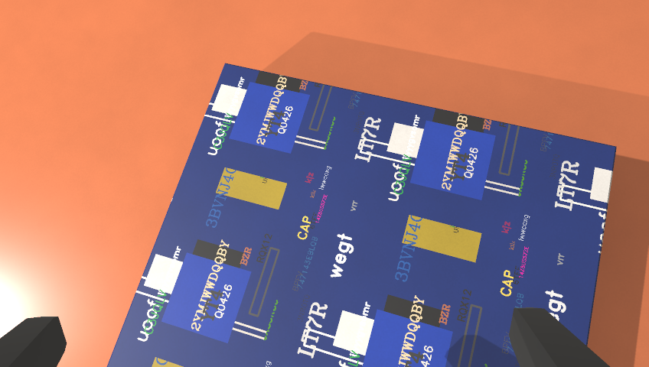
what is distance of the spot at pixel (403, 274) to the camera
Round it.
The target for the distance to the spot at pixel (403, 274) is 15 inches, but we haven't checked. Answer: The depth is 8 inches.
